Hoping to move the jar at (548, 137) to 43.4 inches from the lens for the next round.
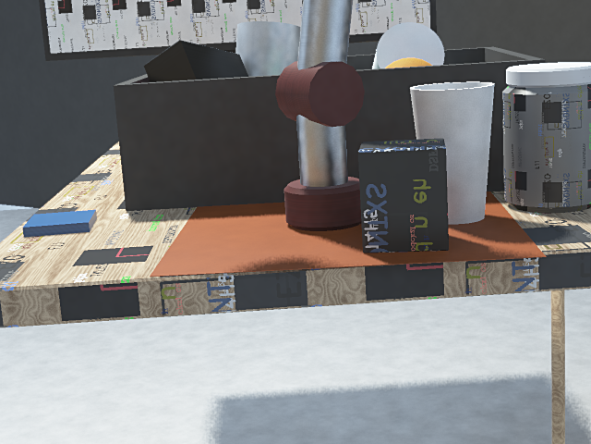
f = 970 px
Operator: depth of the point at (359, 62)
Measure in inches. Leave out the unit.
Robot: 46.4
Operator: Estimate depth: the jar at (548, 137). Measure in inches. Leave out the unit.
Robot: 31.2
